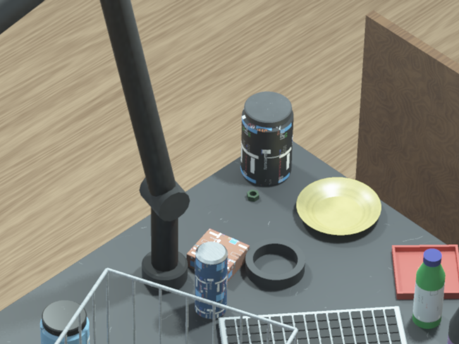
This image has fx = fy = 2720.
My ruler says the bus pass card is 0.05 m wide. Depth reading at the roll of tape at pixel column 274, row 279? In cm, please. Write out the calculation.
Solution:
True size ≈ 9.9 cm
Edge pixels: (245, 264), (304, 264)
Size in pixels = 304 - 245 = 59 px
Depth = focal length * true size / size in pixels = 2720 * 9.9 / 59 = 456.4 cm
